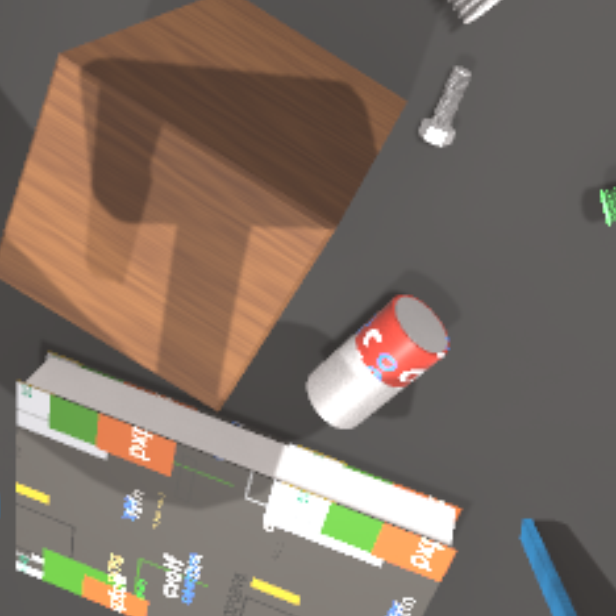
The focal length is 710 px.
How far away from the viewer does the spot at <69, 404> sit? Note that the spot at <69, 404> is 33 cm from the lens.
33 cm
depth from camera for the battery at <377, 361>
approximately 26.5 cm
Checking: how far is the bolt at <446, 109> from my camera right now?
approximately 22.7 cm
